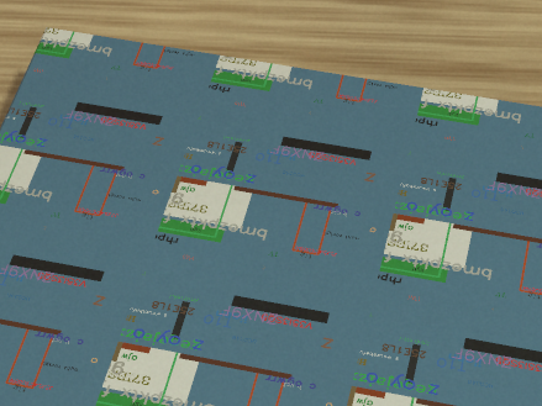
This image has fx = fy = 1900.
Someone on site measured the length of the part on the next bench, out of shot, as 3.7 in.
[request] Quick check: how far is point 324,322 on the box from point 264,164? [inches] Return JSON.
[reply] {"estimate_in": 2.4}
